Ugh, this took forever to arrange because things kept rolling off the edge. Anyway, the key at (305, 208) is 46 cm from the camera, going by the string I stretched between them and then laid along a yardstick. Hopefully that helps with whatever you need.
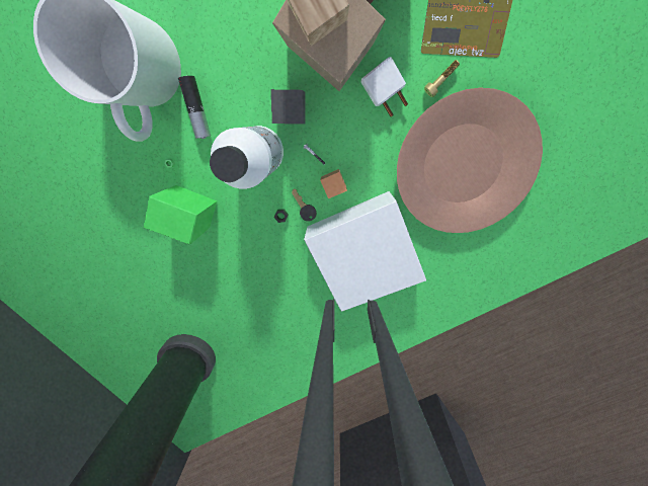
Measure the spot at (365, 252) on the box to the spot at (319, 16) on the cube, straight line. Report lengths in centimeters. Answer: 27.2
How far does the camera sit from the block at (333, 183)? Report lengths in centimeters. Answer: 42
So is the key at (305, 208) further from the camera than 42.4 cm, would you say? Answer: yep
